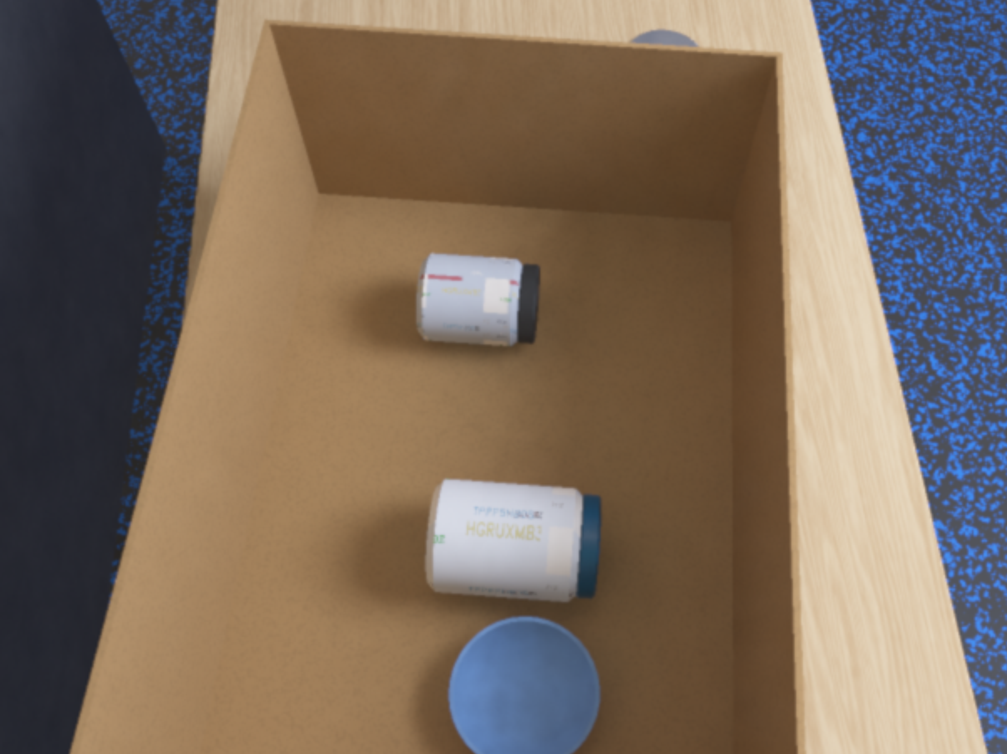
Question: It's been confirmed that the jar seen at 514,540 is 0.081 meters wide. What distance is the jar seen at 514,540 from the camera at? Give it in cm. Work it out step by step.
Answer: True span: about 8.1 cm, as given
Edges: (509, 595), (517, 485)
Span in the image = sqrt((517 - 509)^2 + (595 - 485)^2) = 110 px
Focal length: about 1090 px
Depth = focal length * true span / span in the image = 1090 * 8.1 / 110 = 80.3 cm
